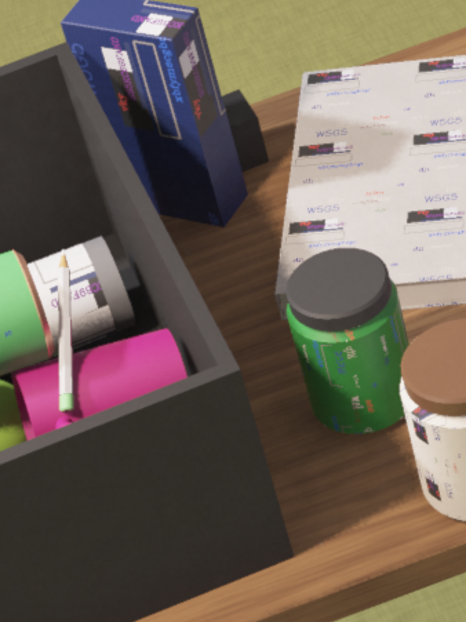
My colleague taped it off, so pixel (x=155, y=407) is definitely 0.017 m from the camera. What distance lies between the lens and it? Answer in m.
Roughly 1.49 m. The 0.017 m figure must have the wrong number or unit.
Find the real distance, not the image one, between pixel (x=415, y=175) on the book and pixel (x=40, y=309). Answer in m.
roughly 0.35 m
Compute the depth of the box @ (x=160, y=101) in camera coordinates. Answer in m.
1.8 m.
